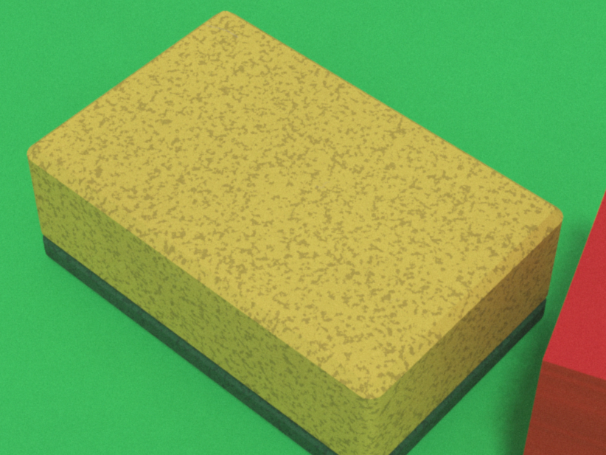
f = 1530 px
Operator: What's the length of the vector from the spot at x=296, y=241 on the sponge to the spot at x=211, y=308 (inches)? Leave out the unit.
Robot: 0.8
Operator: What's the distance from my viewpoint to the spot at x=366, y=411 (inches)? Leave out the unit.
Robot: 10.9
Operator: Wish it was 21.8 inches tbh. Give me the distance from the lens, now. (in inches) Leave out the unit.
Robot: 10.9
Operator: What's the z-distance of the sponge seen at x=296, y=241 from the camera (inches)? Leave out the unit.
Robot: 11.6
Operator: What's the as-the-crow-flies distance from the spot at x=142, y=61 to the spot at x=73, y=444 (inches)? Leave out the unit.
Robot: 4.4
